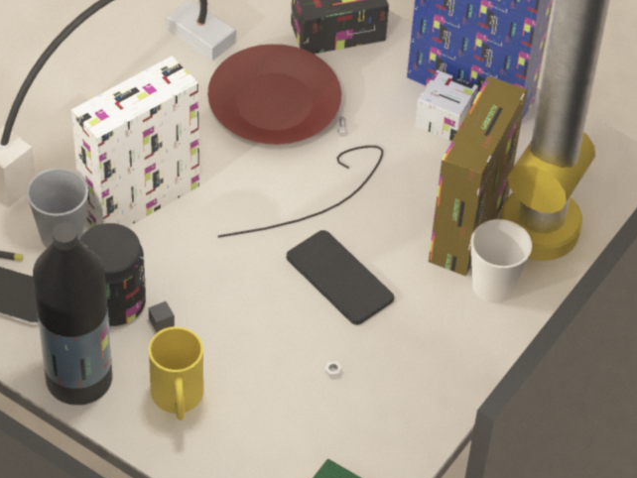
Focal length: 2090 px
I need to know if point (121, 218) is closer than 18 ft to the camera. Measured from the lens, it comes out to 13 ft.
yep

